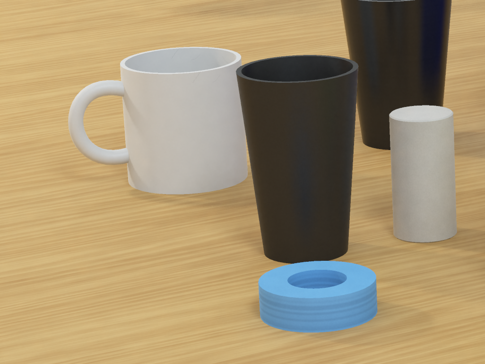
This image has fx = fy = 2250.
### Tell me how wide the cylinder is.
Around 3.7 cm across.

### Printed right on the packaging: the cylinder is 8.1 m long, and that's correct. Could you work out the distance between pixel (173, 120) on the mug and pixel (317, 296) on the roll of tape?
Around 28.8 cm, point to point.

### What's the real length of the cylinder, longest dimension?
About 8.1 cm, going by the photo. Is 8.1 m a typo?

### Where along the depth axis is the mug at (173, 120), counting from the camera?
Roughly 142.8 cm from the viewpoint.

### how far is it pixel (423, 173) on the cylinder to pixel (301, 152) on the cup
That's roughly 8.2 cm.

